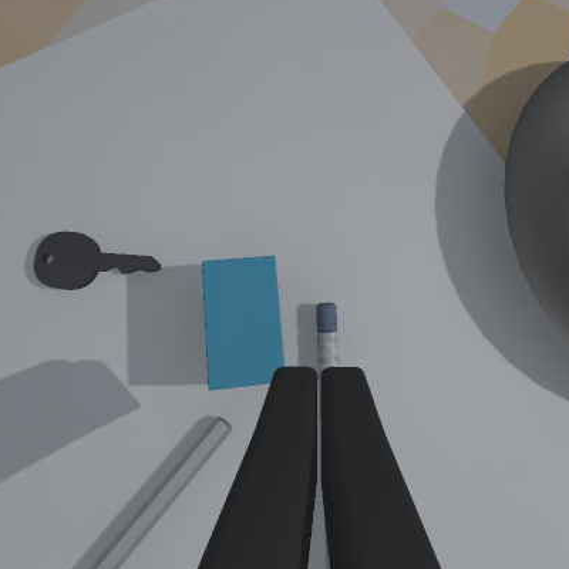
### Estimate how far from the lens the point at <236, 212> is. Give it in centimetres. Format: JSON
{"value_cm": 15.8}

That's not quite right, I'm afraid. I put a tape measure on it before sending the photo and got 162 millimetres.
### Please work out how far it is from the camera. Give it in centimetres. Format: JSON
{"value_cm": 16.2}

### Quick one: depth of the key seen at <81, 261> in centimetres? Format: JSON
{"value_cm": 15.4}

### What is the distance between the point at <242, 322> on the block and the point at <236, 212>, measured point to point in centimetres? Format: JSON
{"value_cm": 5.1}

